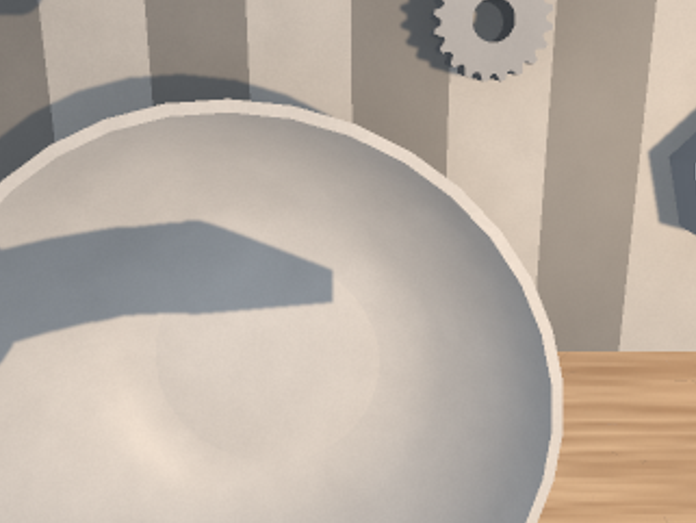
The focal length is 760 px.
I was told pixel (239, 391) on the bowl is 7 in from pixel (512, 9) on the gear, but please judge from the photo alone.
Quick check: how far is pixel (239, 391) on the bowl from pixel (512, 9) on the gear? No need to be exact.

approx. 6 in

